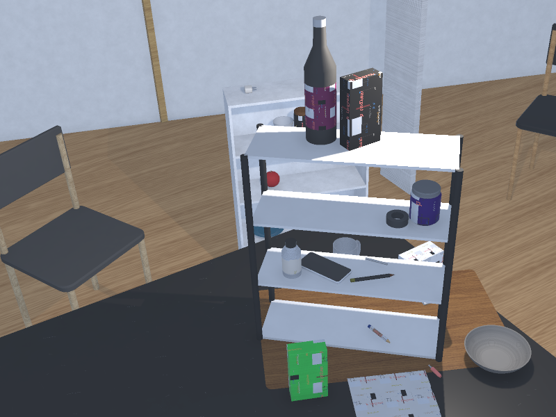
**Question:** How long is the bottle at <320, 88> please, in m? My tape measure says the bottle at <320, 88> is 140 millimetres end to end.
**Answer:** 0.14

